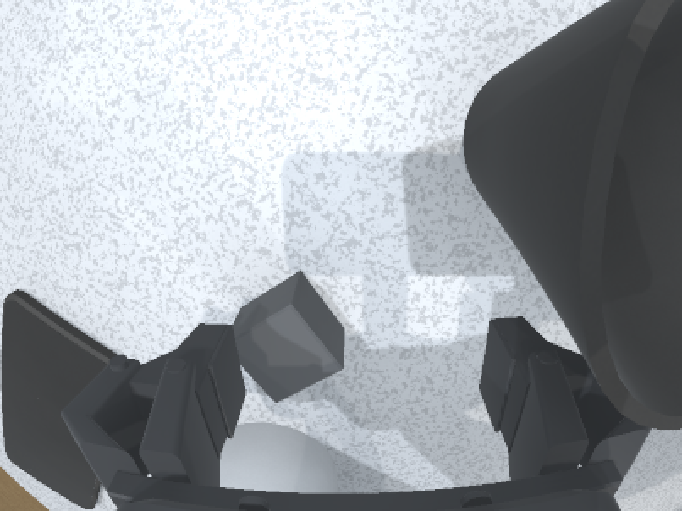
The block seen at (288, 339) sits 12 cm from the camera.
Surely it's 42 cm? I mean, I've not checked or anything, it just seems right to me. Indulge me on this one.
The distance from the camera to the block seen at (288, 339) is 12 cm.
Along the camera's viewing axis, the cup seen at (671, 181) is 9 cm out.
